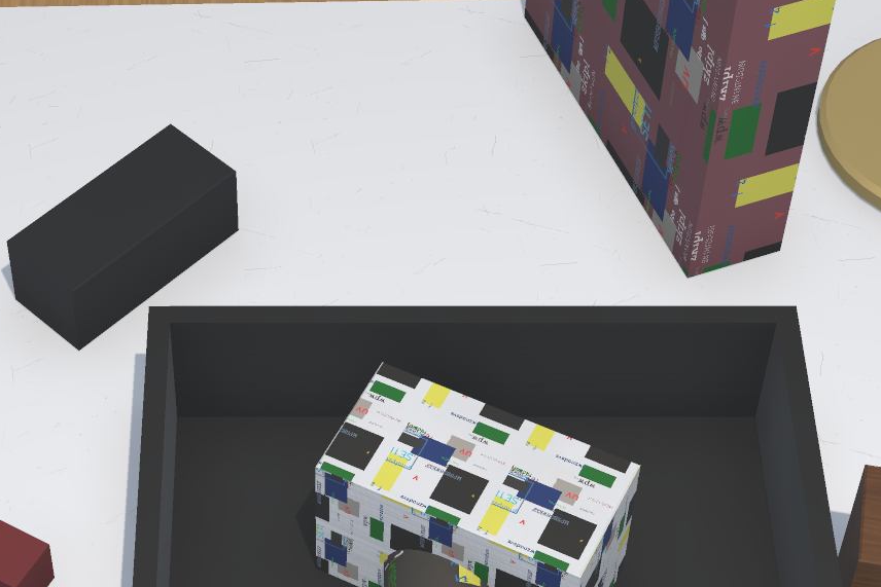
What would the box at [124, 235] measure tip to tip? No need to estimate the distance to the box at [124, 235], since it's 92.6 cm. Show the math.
Distance from the camera: about 92.6 cm (as stated)
Edge pixels: (26, 308), (221, 160)
Apparent size = sqrt((221 - 26)^2 + (308 - 160)^2) = 245 px
Focal length: about 2420 px
Actual size = distance from the camera * apparent size / focal length = 92.6 * 245 / 2420 = 9.4 cm
